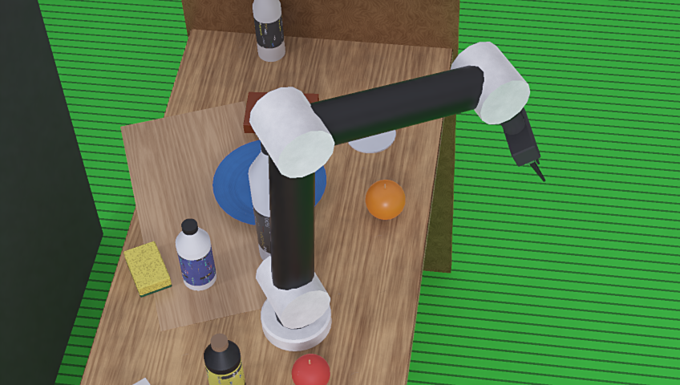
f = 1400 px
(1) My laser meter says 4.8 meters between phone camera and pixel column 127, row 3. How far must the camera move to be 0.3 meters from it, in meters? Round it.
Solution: 4.5 meters
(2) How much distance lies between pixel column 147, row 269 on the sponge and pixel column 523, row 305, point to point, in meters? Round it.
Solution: 1.4 meters
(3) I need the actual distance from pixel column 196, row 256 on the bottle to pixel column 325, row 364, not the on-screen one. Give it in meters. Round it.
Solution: 0.3 meters
